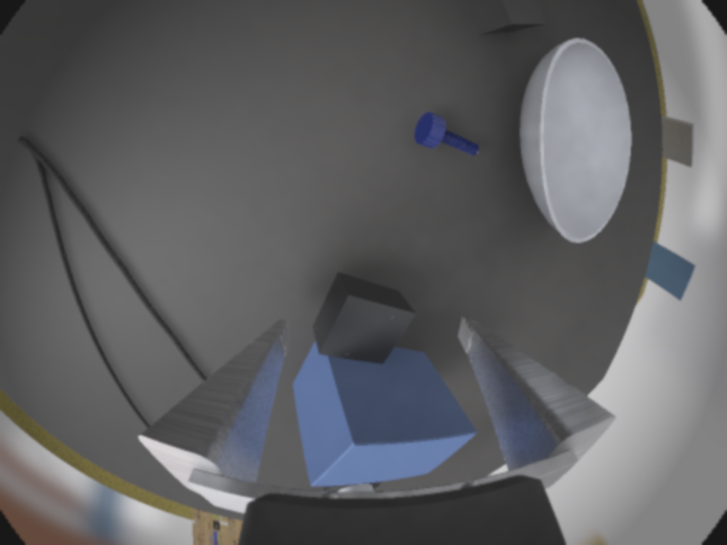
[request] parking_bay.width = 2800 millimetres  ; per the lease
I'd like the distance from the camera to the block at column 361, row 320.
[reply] About 149 millimetres from the camera.
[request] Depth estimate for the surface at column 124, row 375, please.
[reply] Roughly 147 millimetres from the viewpoint.
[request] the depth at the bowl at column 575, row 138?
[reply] Looks like 162 millimetres.
